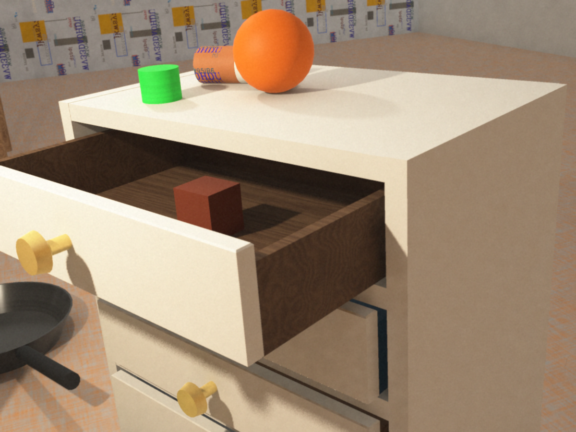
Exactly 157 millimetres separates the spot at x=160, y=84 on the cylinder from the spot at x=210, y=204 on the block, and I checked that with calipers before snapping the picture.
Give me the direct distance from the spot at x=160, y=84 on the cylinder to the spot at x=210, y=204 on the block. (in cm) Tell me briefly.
15.7 cm, going by the figure you gave.
